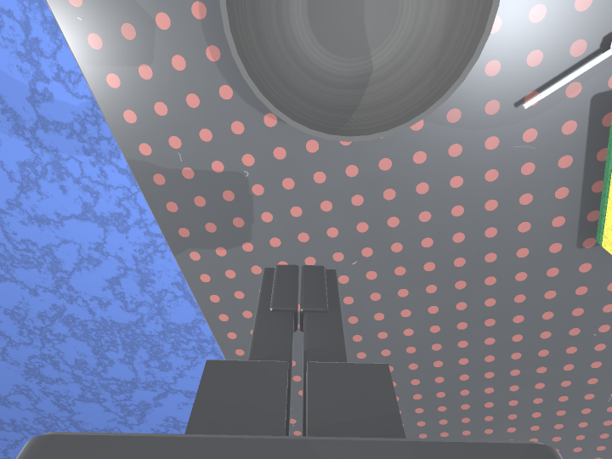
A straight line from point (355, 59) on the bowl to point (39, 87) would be 42 in long.
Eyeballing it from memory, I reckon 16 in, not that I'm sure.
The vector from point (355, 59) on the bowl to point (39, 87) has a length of 42 in.
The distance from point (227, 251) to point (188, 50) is 5.9 in.
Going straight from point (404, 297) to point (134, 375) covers 61.3 in.
